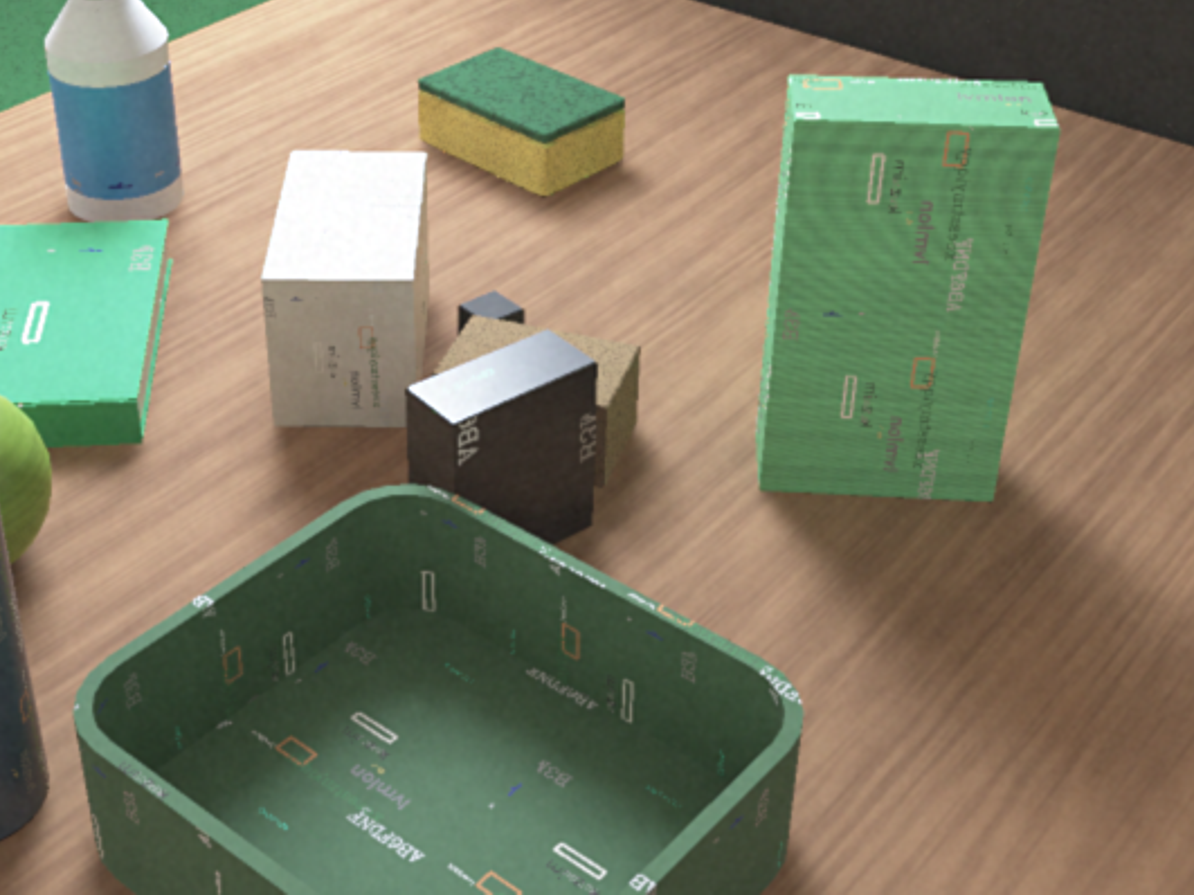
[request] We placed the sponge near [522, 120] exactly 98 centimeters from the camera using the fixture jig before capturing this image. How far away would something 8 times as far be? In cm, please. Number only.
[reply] 784
